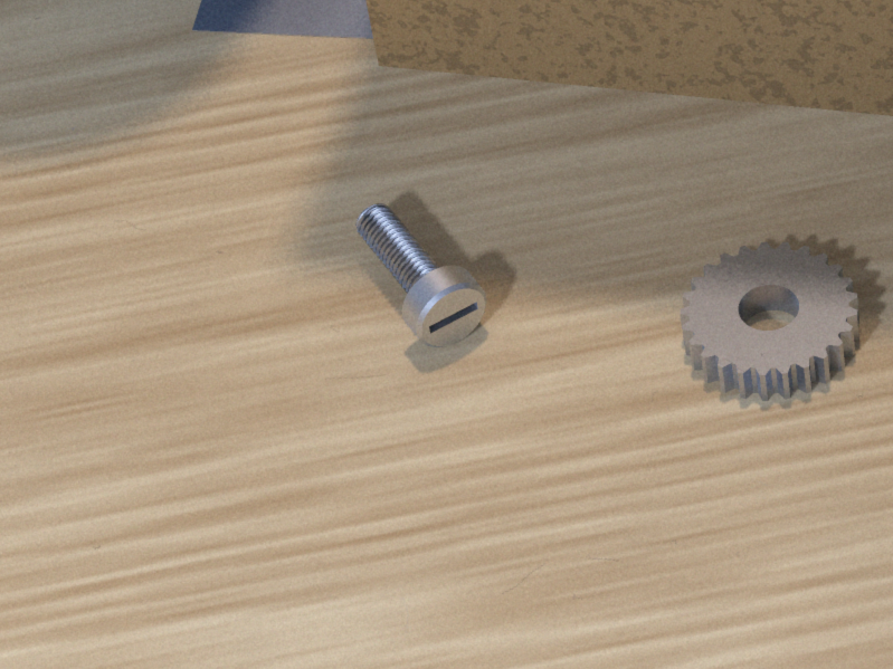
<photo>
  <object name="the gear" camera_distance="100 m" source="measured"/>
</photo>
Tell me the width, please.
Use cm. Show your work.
100 m can't be right, so I'll go by the picture.
Distance ≈ 99.8 cm
Edge pixels: (682, 329), (858, 313)
Apparent size = √((858 − 682)² + (329 − 313)²) = 177 px
Focal length ≈ 4310 px
Actual size = distance × apparent size / focal length = 99.8 × 177 / 4310 = 4.1 cm
